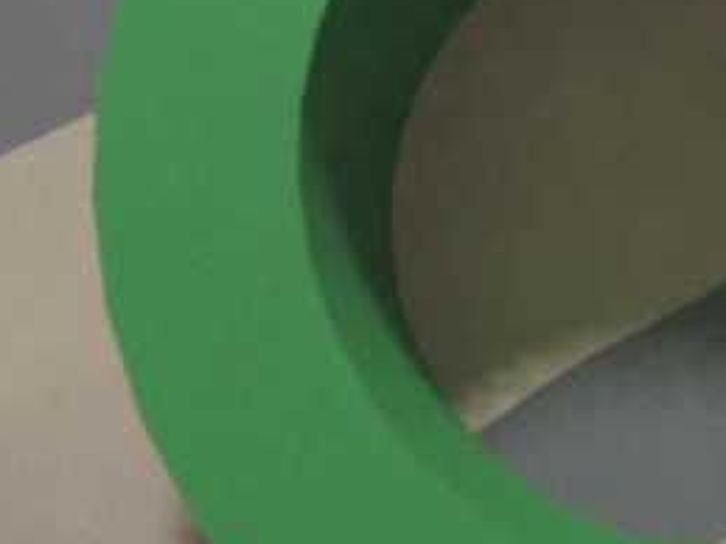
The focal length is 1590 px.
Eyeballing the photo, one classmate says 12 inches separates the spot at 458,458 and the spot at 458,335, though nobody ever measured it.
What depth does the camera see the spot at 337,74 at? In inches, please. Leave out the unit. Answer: 6
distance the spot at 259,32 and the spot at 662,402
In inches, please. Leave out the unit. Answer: 3
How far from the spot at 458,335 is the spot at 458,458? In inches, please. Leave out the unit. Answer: 1
